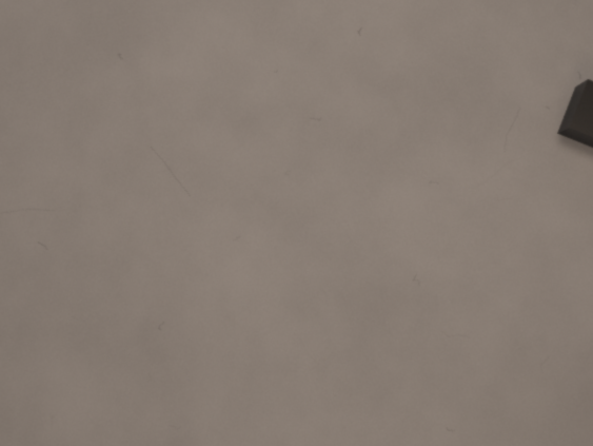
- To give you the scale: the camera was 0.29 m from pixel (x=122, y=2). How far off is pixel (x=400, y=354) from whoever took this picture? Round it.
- 0.28 m from the camera.
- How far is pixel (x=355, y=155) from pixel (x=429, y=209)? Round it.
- Straight line: 0.04 m.
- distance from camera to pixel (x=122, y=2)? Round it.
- It's 0.29 m away.
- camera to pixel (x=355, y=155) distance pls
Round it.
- 0.29 m from the camera.
